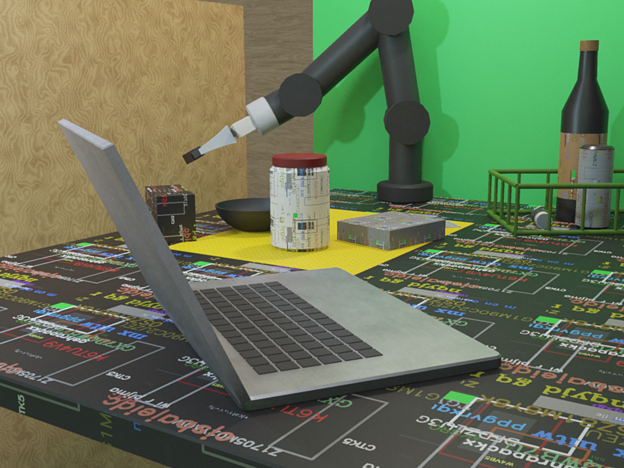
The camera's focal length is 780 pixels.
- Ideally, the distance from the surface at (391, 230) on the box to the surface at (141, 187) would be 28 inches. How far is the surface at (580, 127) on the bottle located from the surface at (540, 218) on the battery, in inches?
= 6.6
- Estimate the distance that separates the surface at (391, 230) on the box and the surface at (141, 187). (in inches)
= 26.7
